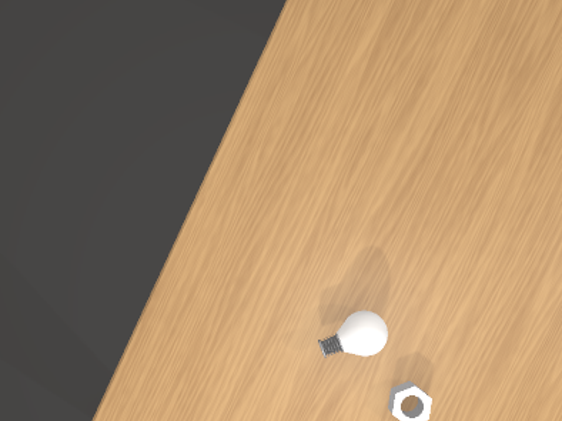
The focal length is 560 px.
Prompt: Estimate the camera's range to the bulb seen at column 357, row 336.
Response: 375 mm

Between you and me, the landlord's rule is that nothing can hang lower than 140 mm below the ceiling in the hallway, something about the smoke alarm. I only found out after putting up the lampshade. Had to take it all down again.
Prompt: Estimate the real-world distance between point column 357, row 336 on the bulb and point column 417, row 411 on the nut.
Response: 79 mm

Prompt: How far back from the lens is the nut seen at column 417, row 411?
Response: 399 mm

